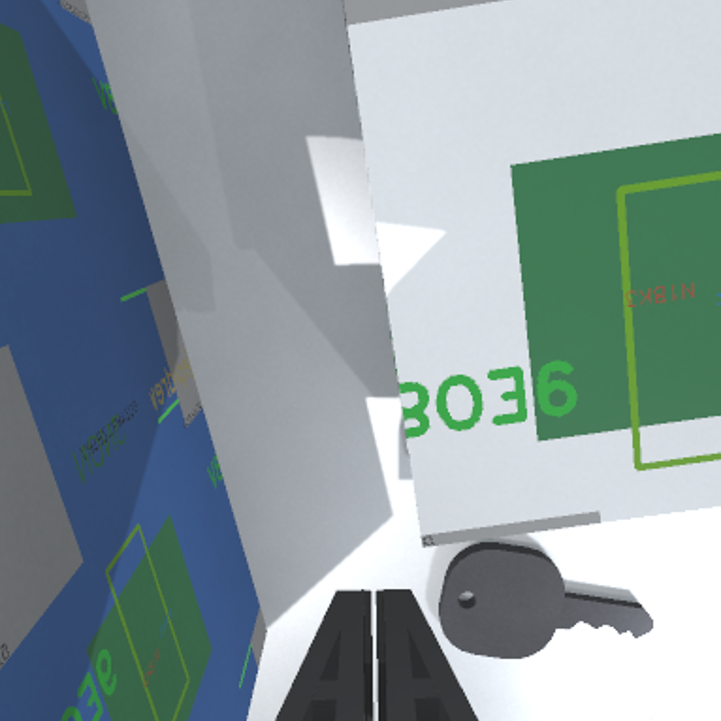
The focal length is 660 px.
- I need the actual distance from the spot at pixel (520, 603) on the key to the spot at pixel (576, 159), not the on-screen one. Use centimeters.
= 9.5
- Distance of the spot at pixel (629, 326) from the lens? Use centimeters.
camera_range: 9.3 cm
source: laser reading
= 9.3
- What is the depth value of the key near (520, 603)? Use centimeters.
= 14.1
